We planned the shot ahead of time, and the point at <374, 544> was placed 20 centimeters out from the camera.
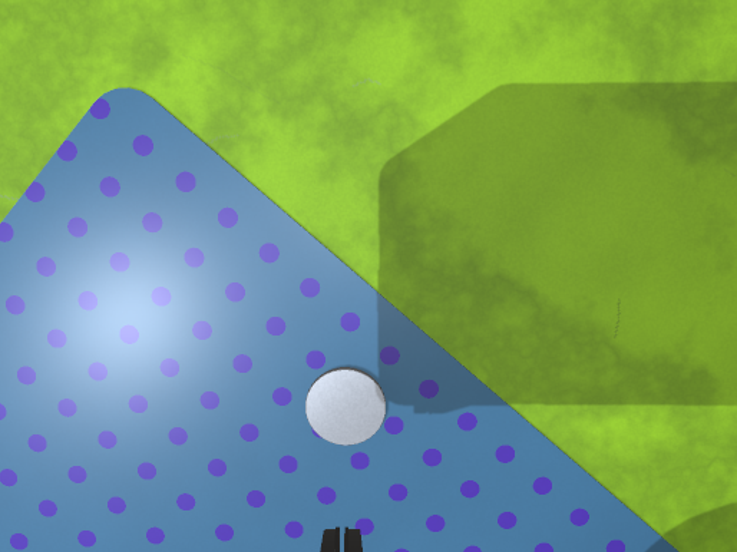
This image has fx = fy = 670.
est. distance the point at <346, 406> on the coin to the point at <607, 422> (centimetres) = 7.4
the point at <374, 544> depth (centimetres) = 20
